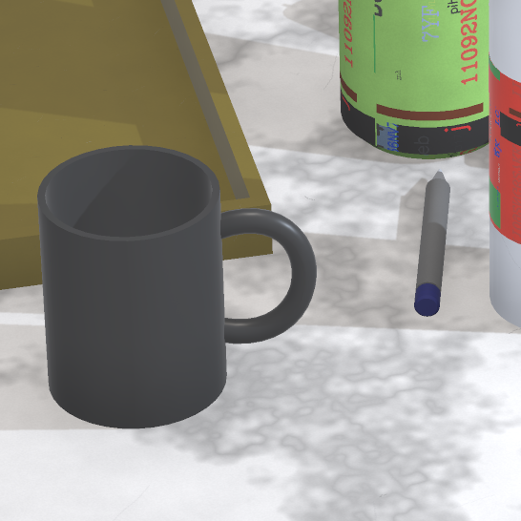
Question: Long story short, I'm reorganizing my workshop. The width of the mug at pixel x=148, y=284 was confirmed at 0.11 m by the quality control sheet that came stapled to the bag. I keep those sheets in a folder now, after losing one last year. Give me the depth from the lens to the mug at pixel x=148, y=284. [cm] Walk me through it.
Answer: Real size = 11.0 cm (your figure)
Edges: (42, 292), (316, 276)
Size in pixels = sqrt((316 - 42)^2 + (292 - 276)^2) = 274 px
Focal length ≈ 4810 px
Depth = focal length * real size / size in pixels = 4810 * 11.0 / 274 = 193.1 cm
